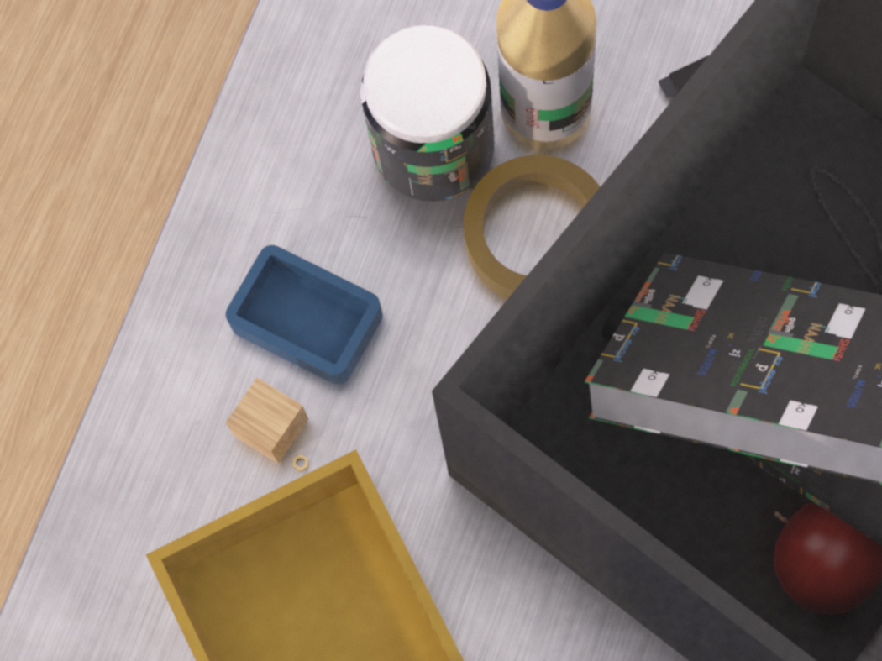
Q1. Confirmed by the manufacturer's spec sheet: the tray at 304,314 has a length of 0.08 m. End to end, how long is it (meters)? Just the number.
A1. 0.08

